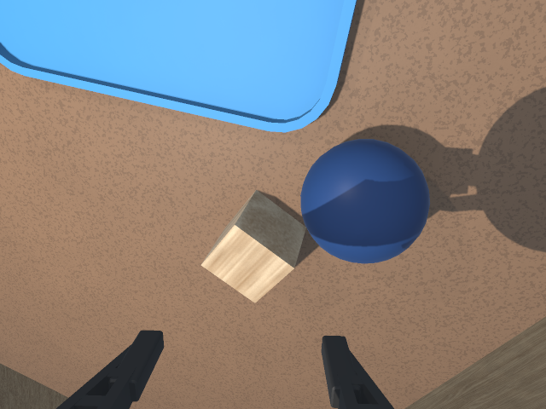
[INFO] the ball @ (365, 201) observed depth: 15 centimetres
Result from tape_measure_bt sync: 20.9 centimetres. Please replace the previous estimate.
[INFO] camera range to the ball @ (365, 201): 20.9 centimetres
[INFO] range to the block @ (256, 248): 28.3 centimetres
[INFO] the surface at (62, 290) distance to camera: 49.8 centimetres
